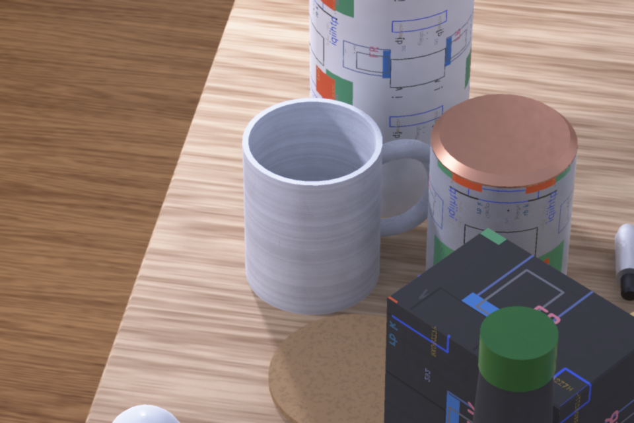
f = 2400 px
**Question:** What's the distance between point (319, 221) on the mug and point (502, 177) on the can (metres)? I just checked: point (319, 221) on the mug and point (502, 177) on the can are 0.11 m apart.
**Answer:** It comes to 0.11 m.

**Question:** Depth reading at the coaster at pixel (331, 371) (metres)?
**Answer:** It's 1.322 m away.

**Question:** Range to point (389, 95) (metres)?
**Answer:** The camera is 1.37 m from point (389, 95).

